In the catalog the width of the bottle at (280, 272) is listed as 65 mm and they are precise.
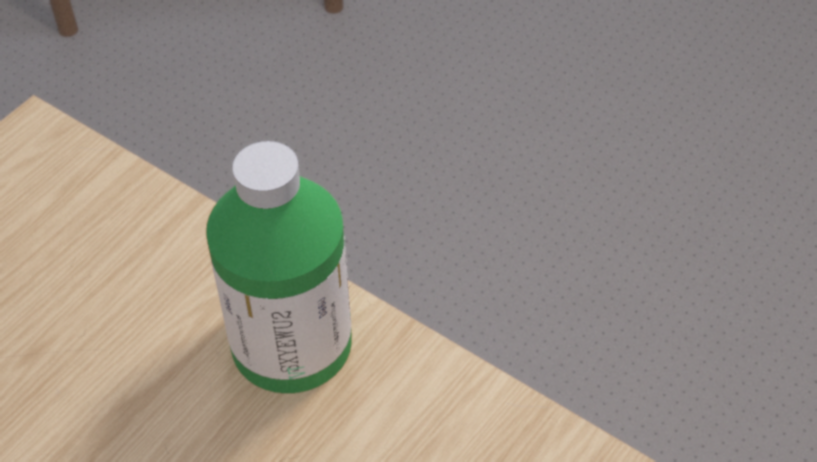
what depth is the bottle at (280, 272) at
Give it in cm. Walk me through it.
Real size ≈ 6.5 cm (your figure)
Edge pixels: (215, 280), (345, 254)
Size in the image = √((345 − 215)² + (280 − 254)²) = 133 px
Focal length ≈ 1260 px
Distance = focal length × real size / size in the image = 1260 × 6.5 / 133 = 61.6 cm
